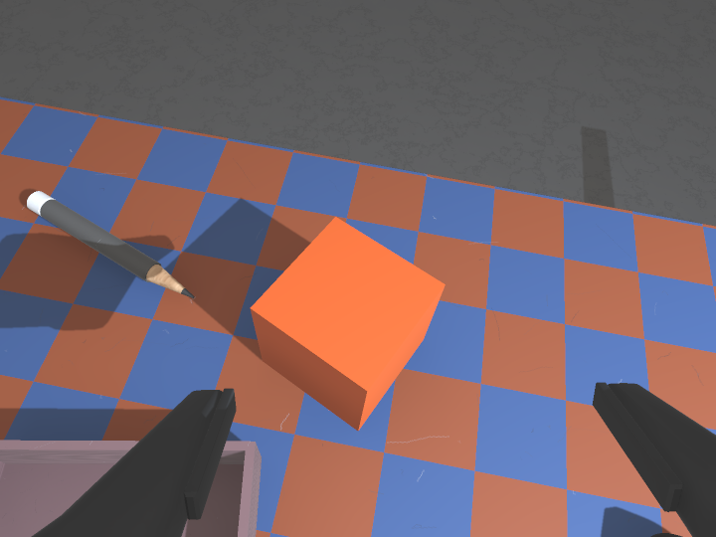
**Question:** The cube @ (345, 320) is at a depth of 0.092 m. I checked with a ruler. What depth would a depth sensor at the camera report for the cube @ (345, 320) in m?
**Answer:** 0.092 m

